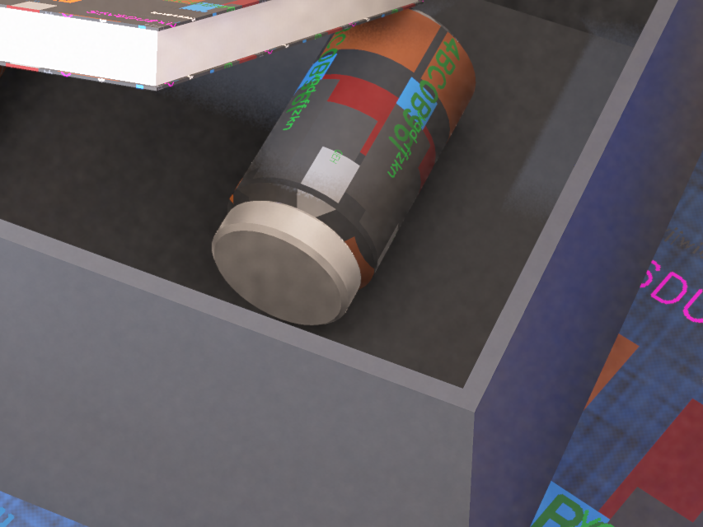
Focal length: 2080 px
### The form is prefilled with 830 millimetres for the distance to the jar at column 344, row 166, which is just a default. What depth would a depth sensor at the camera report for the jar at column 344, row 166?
It's 767 millimetres away.

